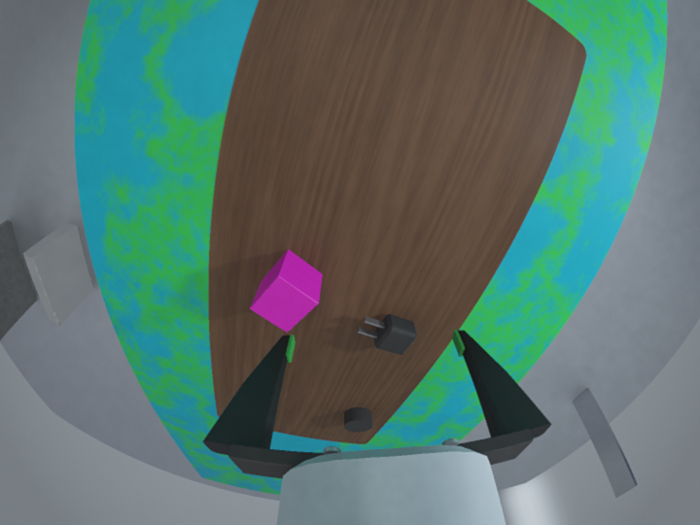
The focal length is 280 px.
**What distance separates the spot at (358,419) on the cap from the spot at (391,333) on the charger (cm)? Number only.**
15.2

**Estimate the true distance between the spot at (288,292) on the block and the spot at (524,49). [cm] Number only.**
23.6

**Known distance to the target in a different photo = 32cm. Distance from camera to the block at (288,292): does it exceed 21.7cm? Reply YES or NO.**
NO

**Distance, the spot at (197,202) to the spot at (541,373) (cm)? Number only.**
197

